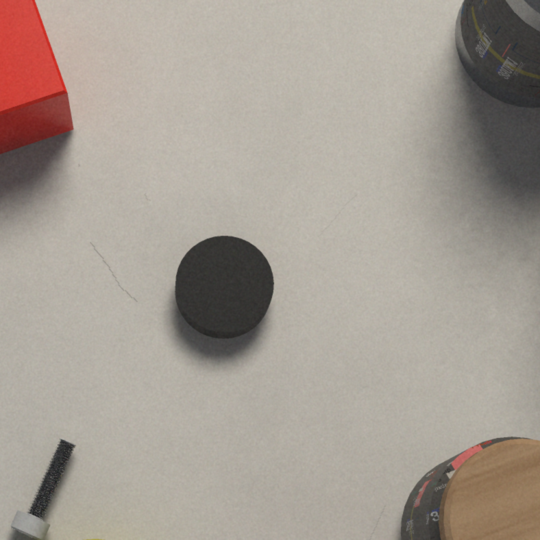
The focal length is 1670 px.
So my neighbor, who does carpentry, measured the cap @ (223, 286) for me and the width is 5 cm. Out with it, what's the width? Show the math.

True size = 5.0 cm, as given
There's nothing to calculate: the width is 5.0 cm.
